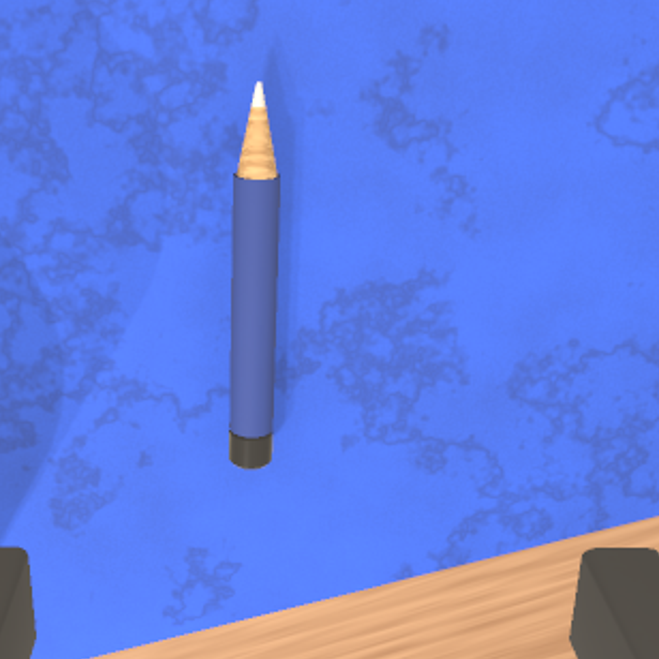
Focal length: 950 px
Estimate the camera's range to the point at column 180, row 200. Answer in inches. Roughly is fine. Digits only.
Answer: 9
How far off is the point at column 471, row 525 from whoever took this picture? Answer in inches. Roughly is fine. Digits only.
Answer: 10
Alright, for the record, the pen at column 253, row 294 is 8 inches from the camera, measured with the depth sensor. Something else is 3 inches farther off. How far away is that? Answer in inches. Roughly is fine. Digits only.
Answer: 11
